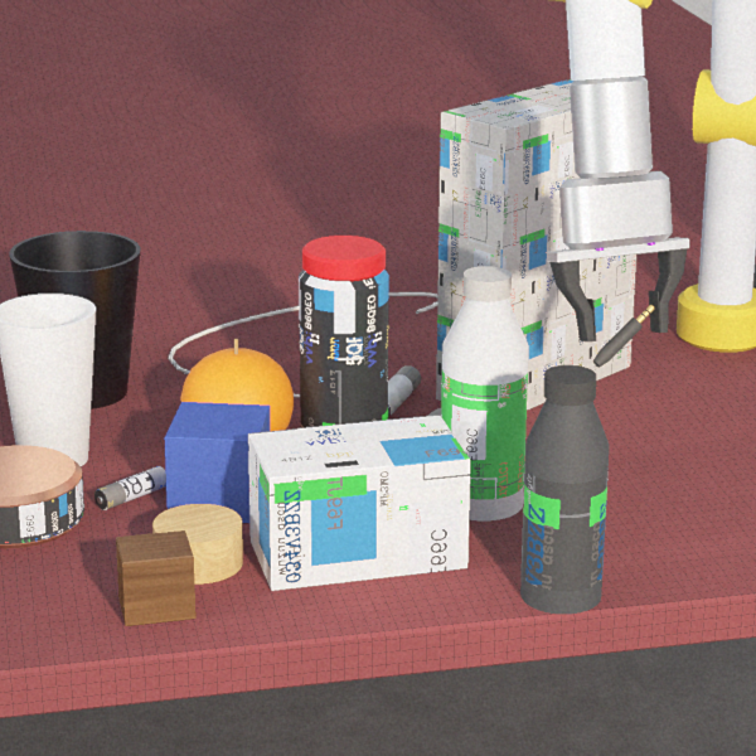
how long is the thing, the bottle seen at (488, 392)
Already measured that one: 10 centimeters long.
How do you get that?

Real size ≈ 10.0 cm, as given
Answer: 10.0 cm
